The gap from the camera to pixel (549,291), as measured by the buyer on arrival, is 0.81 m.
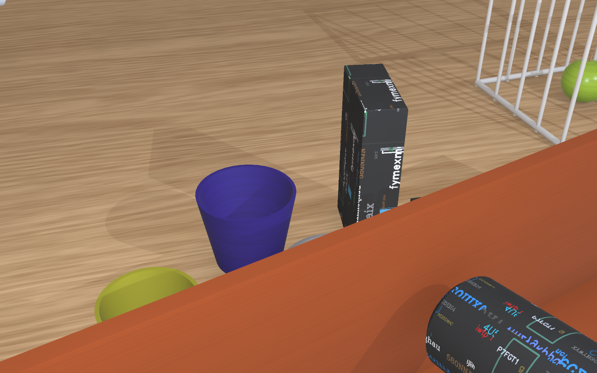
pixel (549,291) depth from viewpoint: 0.81 m.
